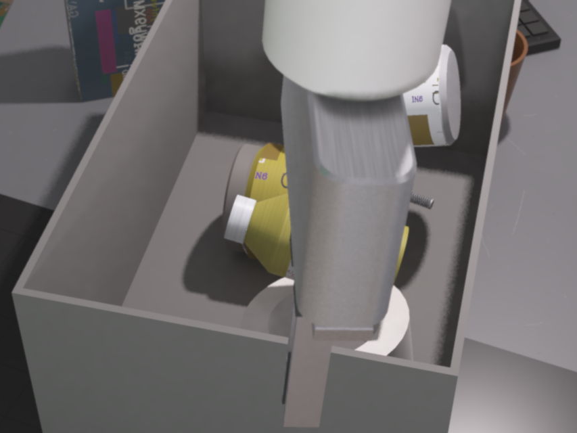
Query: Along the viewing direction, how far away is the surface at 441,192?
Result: 40.1 inches
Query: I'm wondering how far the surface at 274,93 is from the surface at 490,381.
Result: 12.8 inches
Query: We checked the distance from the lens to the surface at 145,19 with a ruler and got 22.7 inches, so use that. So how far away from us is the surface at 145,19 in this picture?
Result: 22.7 inches
